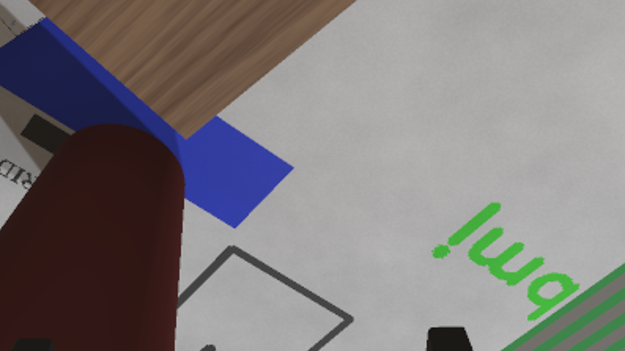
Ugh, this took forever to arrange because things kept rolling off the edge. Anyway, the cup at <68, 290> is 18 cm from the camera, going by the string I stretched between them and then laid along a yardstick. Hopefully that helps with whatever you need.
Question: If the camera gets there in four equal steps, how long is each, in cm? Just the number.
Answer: 4.5

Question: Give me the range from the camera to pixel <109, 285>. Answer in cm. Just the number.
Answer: 18.8

